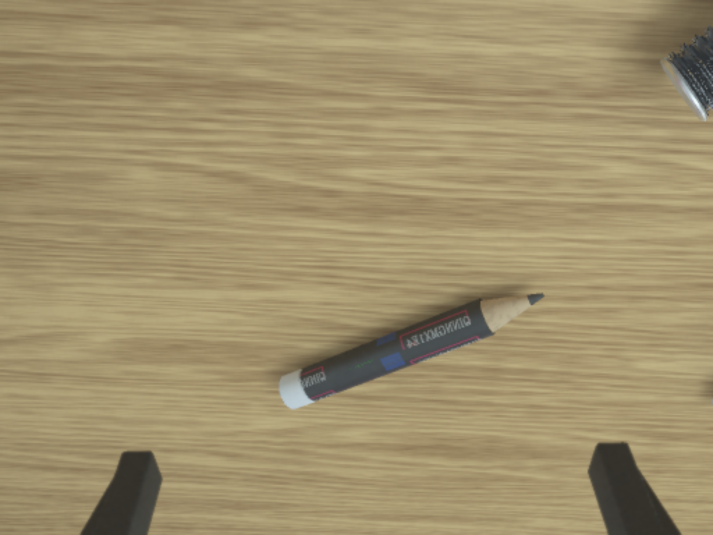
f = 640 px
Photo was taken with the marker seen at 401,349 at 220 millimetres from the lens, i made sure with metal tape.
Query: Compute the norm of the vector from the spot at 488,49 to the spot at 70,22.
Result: 106 millimetres.
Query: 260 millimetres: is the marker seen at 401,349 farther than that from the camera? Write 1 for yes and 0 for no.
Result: 0
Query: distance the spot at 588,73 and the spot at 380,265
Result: 84 millimetres.
